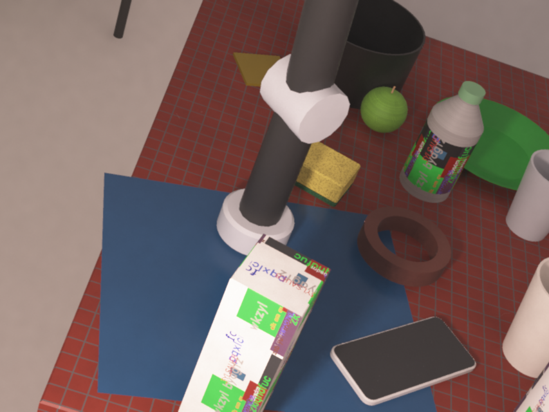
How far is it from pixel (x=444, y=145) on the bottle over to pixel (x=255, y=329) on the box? approximately 50.6 cm
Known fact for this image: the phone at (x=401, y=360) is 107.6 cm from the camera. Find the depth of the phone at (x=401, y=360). 107.6 cm
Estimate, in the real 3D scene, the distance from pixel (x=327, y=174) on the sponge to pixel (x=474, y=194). approximately 23.2 cm
